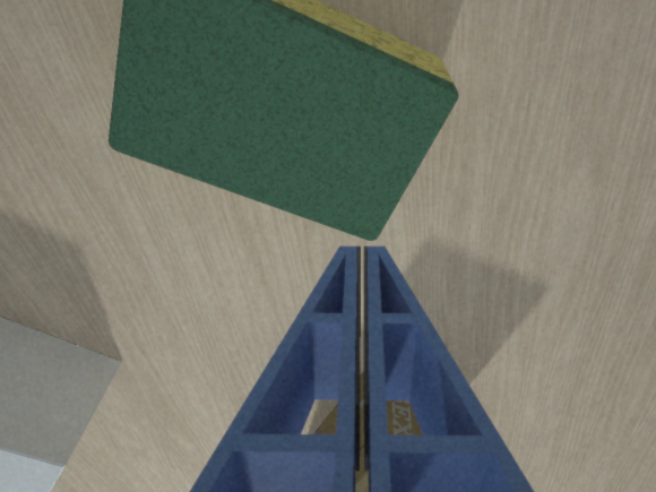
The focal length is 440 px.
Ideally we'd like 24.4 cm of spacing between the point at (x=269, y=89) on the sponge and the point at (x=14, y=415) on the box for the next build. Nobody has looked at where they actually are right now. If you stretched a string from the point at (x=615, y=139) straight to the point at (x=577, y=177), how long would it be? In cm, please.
My estimate is 1.8 cm.
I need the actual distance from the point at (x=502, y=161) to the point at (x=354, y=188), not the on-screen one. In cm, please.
They're about 6.4 cm apart.
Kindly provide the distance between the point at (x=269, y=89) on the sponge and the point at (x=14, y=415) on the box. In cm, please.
~19.2 cm
